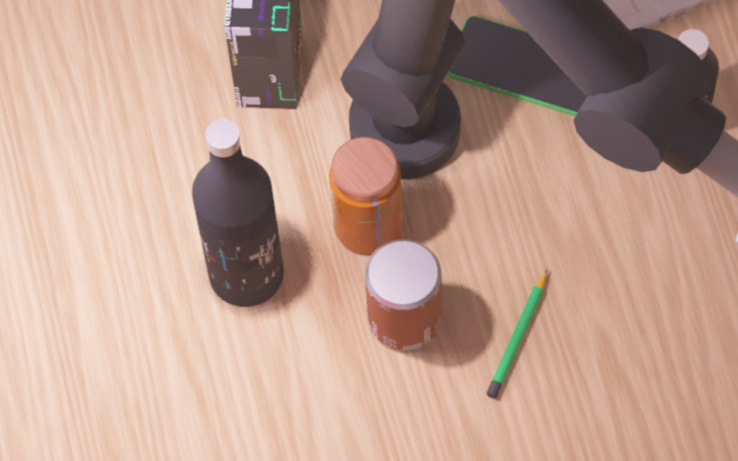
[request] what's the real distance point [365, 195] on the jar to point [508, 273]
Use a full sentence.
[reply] Point [365, 195] on the jar and point [508, 273] are 0.2 metres apart.
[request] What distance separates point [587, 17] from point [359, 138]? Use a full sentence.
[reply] Taking depth into account, point [587, 17] and point [359, 138] are 0.4 metres apart.
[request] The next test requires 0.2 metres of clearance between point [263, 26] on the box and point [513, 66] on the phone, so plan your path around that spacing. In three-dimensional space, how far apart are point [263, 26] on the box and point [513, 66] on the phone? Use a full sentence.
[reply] Measured point to point, point [263, 26] on the box and point [513, 66] on the phone are 0.3 metres apart.
